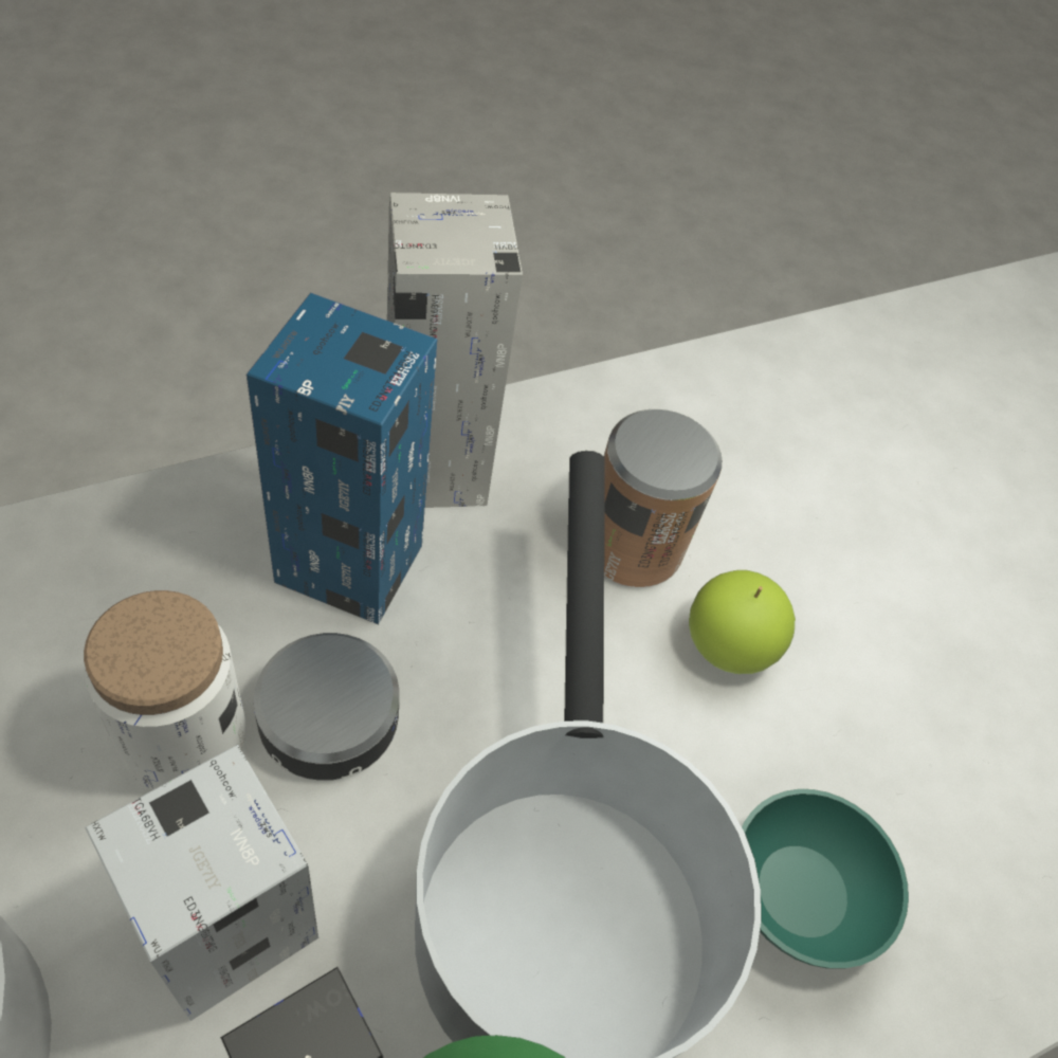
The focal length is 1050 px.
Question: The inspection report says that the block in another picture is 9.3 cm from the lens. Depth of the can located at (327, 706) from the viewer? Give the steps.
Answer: Actual size ≈ 8.3 cm
Opposite edges: (254, 706), (398, 706)
Size in pixels = 398 - 254 = 144 px
Depth = focal length * actual size / size in pixels = 1050 * 8.3 / 144 = 60.5 cm
